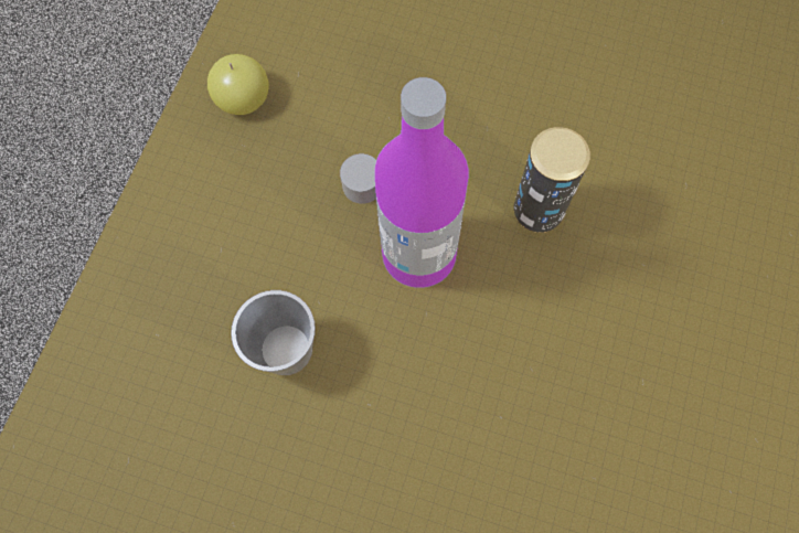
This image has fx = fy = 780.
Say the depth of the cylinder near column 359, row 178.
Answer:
Approximately 79.5 cm
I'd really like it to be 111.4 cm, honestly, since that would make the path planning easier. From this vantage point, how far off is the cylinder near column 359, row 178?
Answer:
Approximately 79.5 cm
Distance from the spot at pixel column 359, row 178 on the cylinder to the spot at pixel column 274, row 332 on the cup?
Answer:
Approximately 17.7 cm
